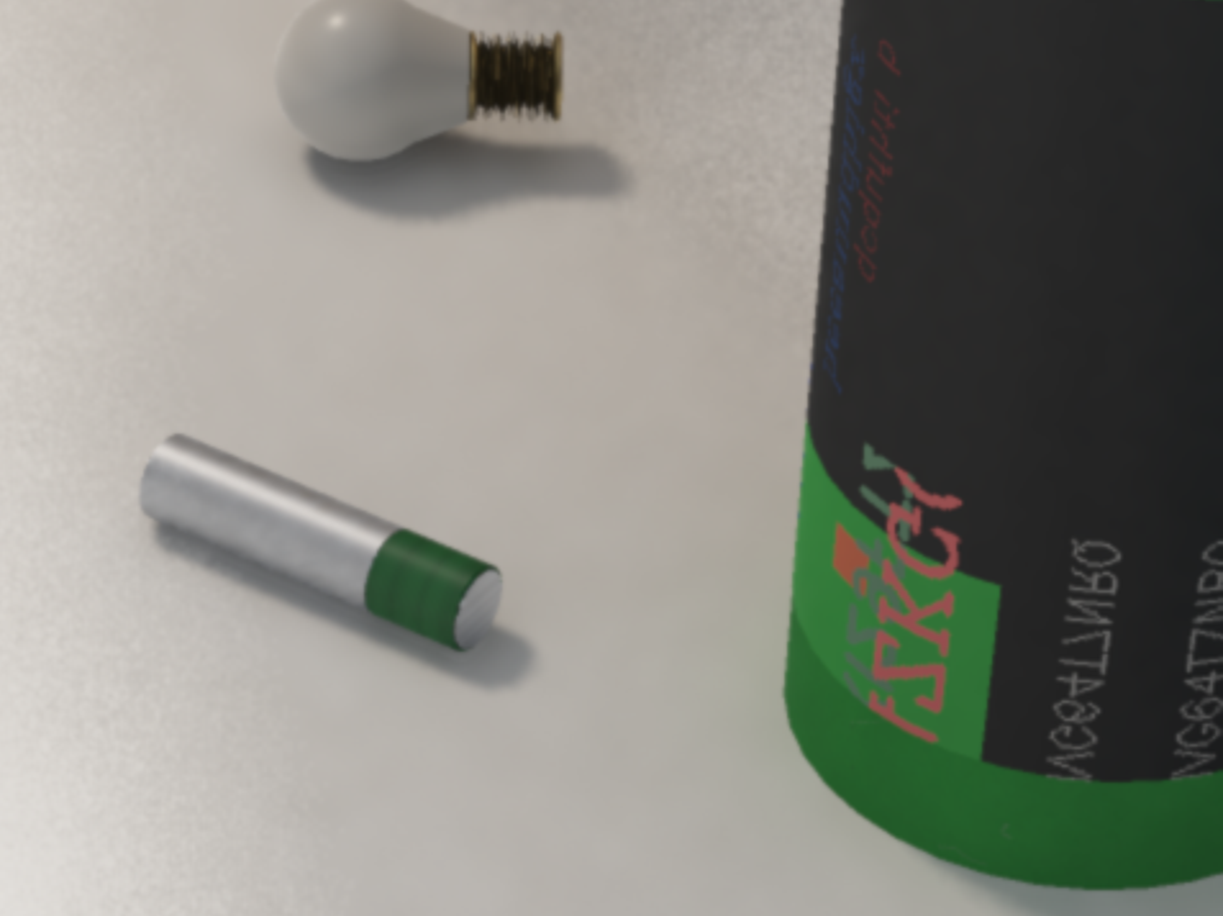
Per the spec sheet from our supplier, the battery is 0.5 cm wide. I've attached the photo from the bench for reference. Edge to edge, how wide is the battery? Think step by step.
Real size ≈ 0.5 cm (your figure)
There's nothing to calculate: the width is 0.5 cm.
